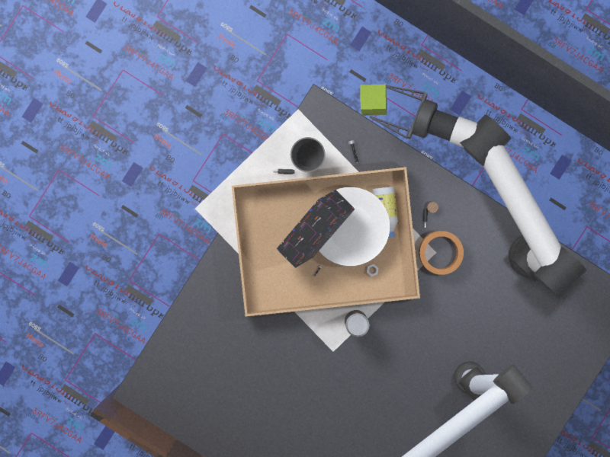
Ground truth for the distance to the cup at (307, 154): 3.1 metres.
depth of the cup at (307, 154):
3.1 metres
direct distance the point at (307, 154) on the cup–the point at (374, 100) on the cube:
0.2 metres
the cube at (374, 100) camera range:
2.9 metres
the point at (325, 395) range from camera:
3.1 metres
